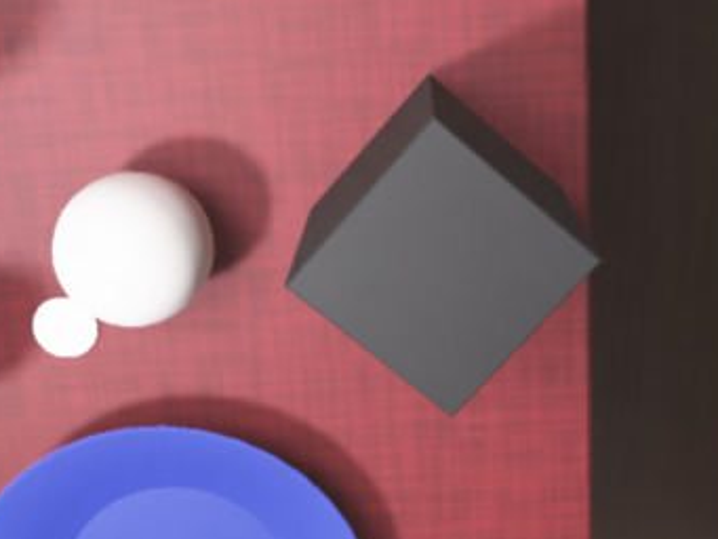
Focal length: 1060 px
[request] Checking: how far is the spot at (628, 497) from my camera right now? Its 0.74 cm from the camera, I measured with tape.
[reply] I think there's been a mix-up: it looks like 128 cm, not 0.74 cm.
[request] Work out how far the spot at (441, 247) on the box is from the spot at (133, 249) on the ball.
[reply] Somewhere around 11.1 cm.
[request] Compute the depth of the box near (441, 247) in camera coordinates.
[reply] 32.6 cm or so.
